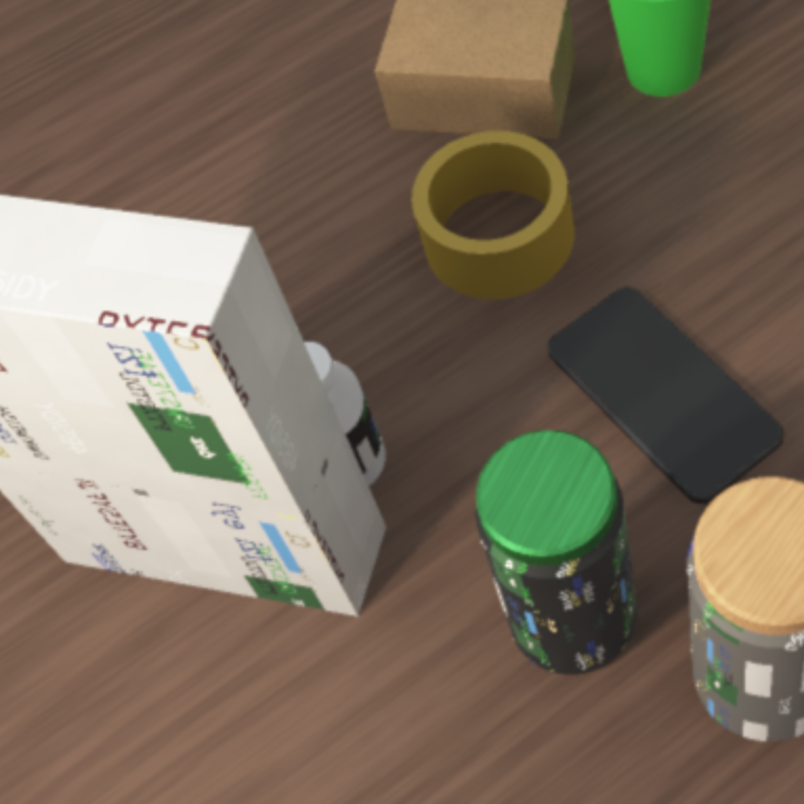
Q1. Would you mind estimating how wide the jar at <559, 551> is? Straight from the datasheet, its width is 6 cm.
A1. I'll go with the given 6 cm.

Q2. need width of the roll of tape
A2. 9 cm wide.

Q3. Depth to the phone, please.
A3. The camera is 77 cm from the phone.

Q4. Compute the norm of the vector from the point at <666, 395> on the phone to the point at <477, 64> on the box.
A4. I get 24 cm.

